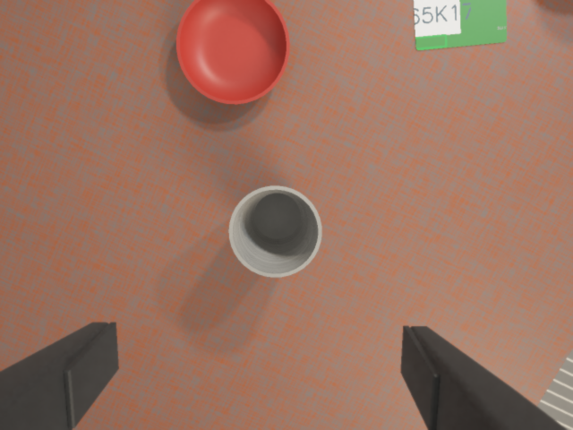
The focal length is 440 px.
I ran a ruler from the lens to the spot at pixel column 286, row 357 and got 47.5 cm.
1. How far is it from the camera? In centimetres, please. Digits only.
47.5
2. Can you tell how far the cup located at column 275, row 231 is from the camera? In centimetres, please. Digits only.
45
